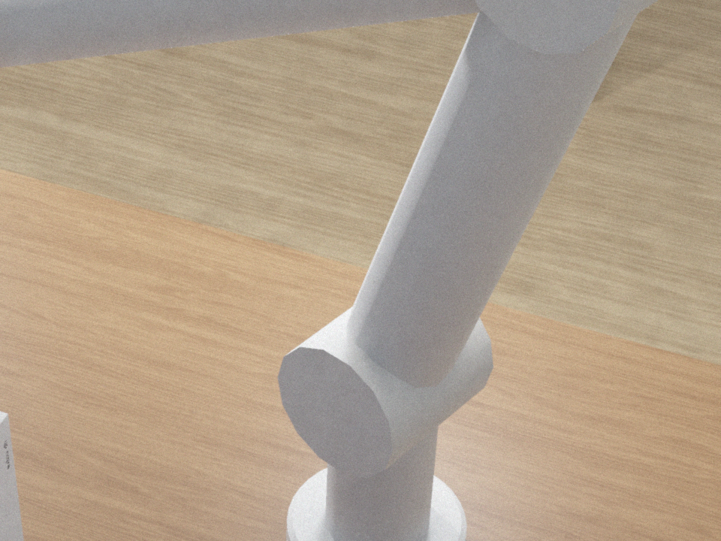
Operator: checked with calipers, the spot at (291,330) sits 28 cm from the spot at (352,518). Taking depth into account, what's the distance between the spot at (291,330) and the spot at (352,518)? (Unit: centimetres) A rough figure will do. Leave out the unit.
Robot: 28
